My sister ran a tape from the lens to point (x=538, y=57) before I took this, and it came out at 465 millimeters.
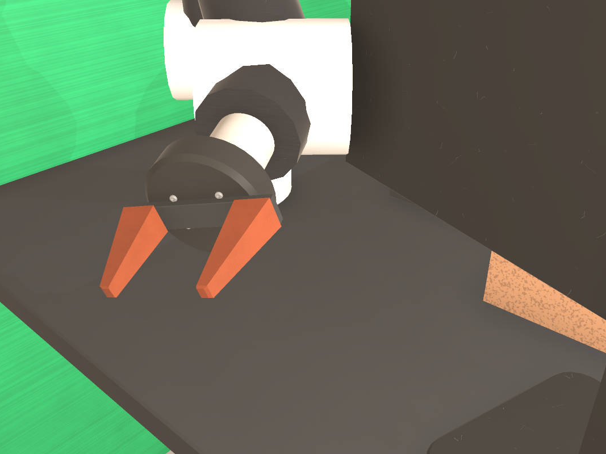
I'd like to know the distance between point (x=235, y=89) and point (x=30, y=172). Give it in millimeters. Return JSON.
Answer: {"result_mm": 651}
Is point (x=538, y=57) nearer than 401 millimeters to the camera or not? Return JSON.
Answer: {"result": false}
